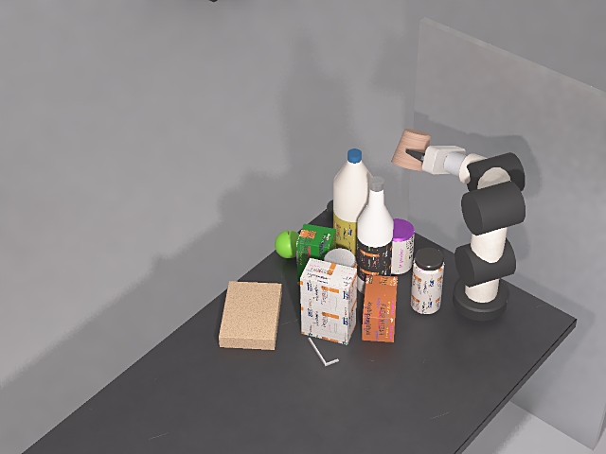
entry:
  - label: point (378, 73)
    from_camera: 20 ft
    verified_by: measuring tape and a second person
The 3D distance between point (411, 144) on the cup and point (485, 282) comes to 1.7 ft.
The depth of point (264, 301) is 10.8 ft.
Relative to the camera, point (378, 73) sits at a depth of 20 ft.
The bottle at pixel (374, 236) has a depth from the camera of 10.5 ft.
